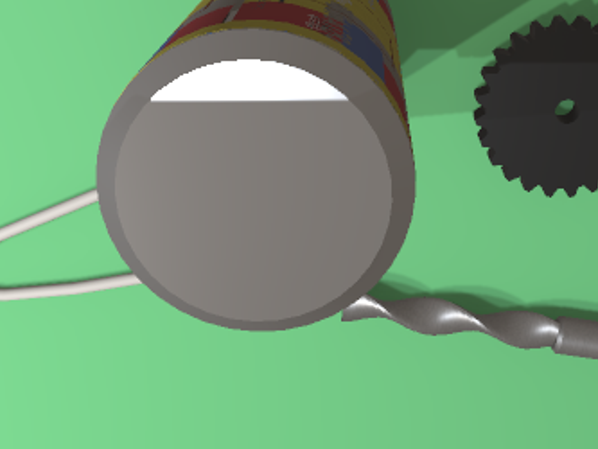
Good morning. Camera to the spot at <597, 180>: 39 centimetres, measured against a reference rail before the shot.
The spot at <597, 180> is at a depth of 39 centimetres.
